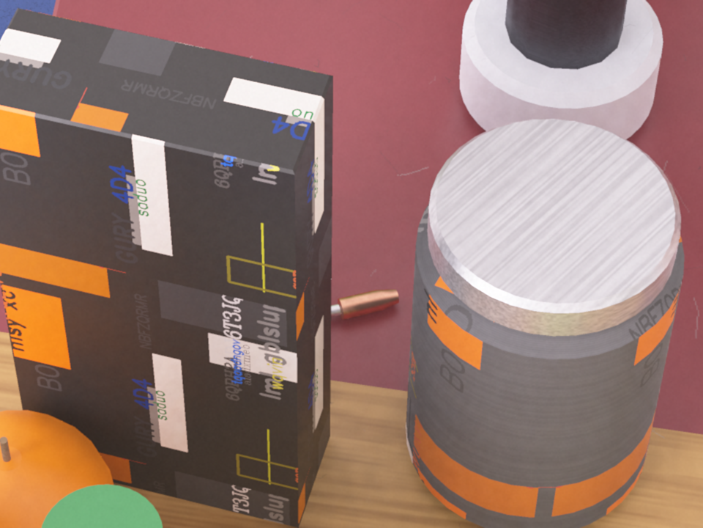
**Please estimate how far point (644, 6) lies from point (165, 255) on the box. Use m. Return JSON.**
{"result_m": 0.275}

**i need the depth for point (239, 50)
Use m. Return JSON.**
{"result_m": 0.886}

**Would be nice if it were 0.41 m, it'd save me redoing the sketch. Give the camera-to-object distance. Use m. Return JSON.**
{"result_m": 0.886}

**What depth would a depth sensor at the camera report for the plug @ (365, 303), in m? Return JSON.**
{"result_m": 0.801}

